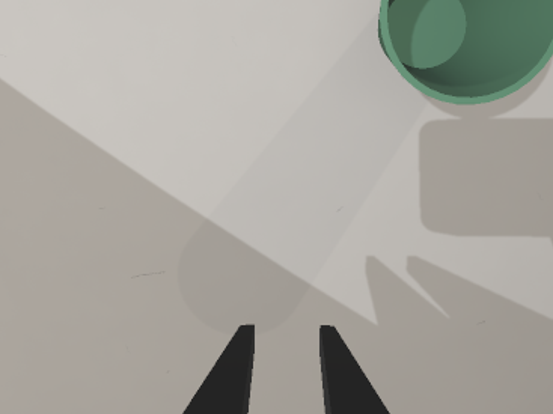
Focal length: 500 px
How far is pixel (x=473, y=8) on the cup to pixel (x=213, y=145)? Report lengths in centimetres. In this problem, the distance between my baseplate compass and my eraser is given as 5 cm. 16.8
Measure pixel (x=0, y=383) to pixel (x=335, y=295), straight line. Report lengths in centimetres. 24.1
